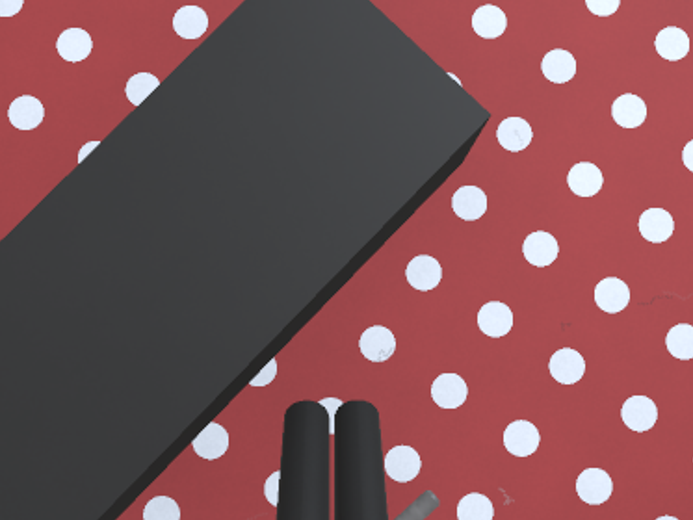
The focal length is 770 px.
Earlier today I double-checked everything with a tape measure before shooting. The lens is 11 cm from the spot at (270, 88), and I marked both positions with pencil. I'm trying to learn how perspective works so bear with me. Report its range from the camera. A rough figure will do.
11 cm.
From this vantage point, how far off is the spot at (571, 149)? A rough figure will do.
14 cm.
